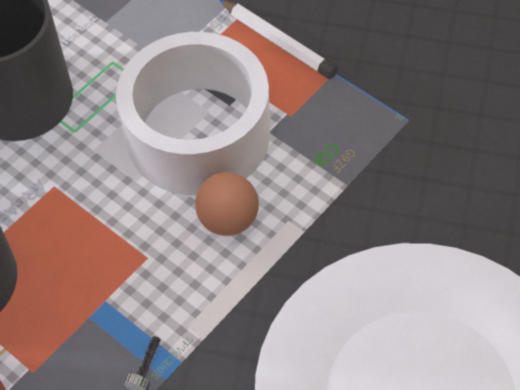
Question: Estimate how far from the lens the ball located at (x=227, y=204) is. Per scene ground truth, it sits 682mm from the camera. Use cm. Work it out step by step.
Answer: Distance from the camera ≈ 68.2 cm (from the question)
No estimate is needed, so the answer is 68.2 cm.
